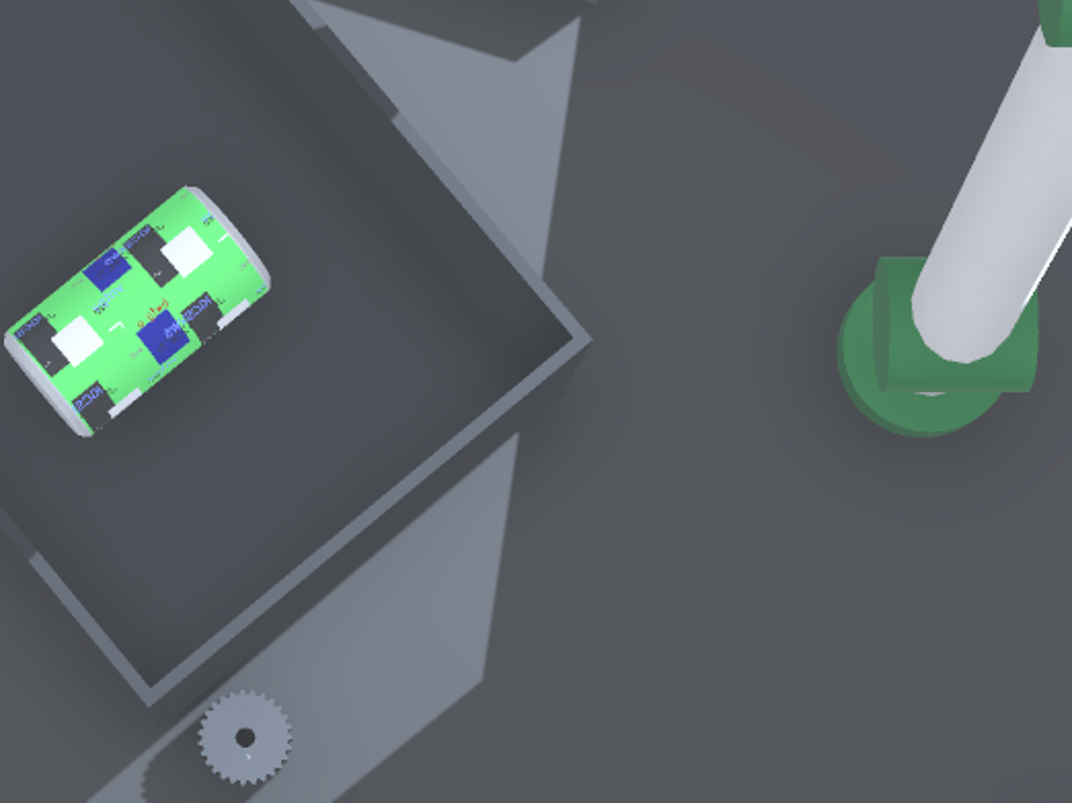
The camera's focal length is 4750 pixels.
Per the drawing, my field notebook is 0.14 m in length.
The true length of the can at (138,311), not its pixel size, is 0.12 m.
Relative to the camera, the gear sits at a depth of 2.32 m.
